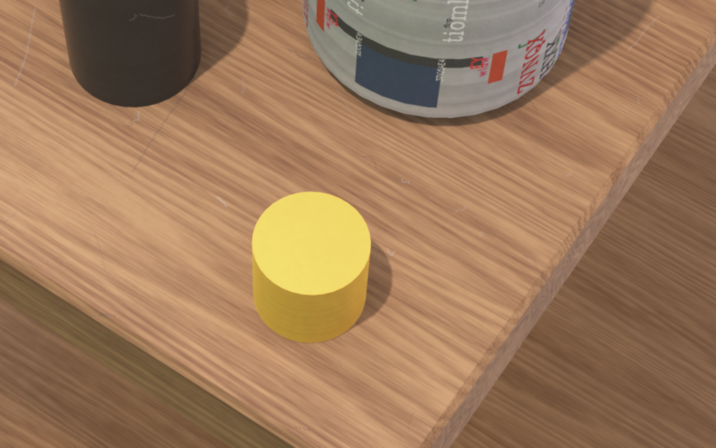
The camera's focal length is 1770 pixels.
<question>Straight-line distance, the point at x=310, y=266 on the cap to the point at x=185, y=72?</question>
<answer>8 centimeters.</answer>
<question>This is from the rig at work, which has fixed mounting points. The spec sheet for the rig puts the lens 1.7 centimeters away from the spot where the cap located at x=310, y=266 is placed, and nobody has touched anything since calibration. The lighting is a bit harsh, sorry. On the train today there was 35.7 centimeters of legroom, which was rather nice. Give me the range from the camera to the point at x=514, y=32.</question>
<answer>44.4 centimeters.</answer>
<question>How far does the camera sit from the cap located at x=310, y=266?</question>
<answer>That 1.7 centimeters doesn't fit this picture. I'd estimate 42.3 centimeters.</answer>
